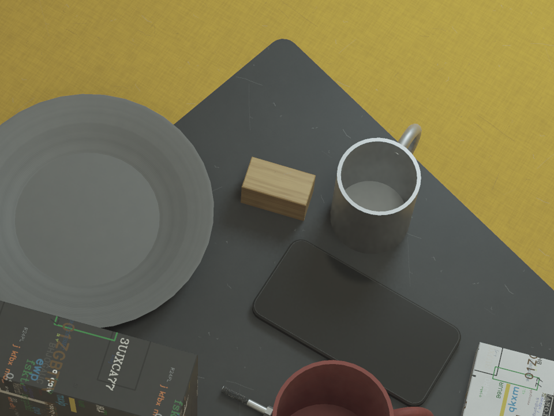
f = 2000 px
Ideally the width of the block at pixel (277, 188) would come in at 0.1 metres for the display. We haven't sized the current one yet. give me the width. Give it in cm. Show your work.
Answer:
Distance ≈ 162.9 cm
Edges: (244, 179), (310, 198)
Size in pixels = √((310 − 244)² + (198 − 179)²) = 69 px
True size = distance × size in pixels / focal length = 162.9 × 69 / 2000 = 5.6 cm
